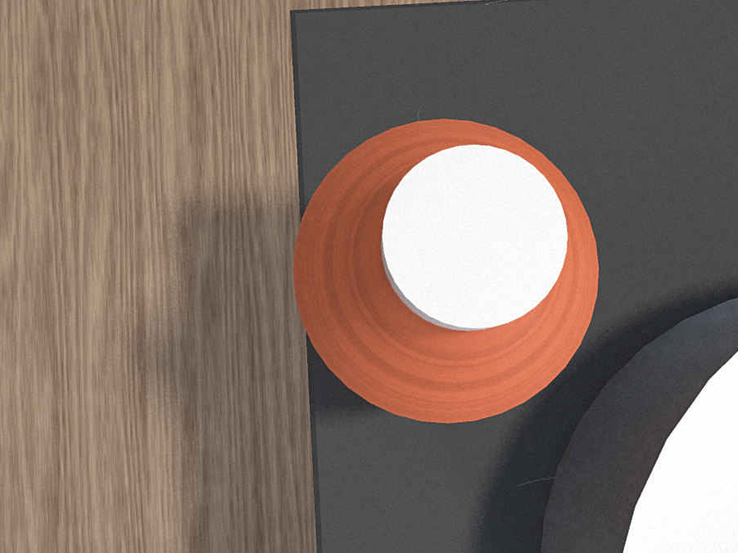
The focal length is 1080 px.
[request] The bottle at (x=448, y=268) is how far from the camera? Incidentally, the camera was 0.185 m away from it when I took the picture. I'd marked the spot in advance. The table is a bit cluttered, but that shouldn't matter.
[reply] 0.185 m.
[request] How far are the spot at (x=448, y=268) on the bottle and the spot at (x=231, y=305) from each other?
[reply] 1.03 m.
